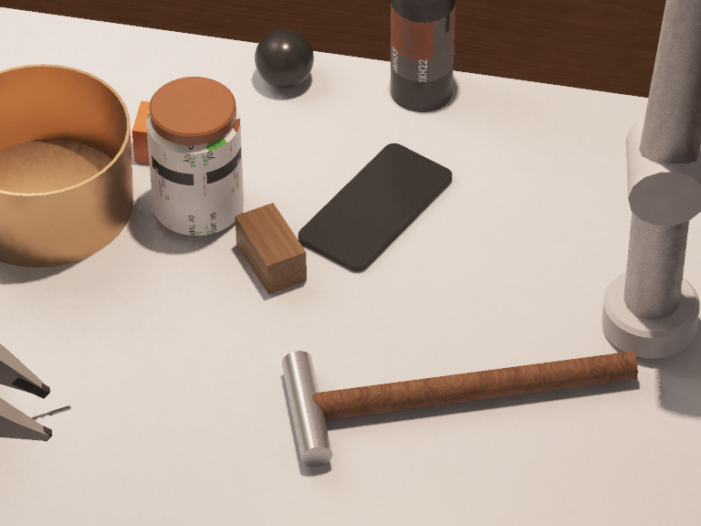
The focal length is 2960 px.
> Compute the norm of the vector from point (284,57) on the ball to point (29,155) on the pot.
approx 0.8 ft
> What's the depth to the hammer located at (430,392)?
About 8.4 ft from the camera.
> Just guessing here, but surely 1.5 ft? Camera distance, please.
It's about 8.4 ft away.
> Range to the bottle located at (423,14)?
I'd estimate 8.9 ft.
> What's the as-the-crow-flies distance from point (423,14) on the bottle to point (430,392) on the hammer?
roughly 1.3 ft
